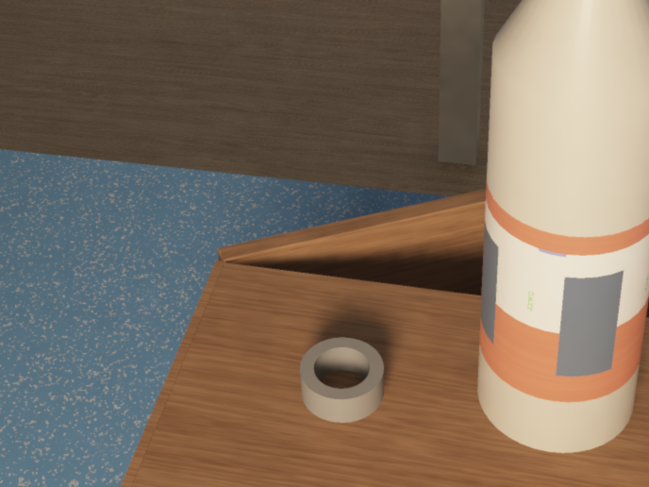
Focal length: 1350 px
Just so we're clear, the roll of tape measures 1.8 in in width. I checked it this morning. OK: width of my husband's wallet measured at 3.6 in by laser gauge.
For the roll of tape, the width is 1.8 in.
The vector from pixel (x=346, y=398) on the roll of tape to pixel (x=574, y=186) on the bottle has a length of 7.8 in.
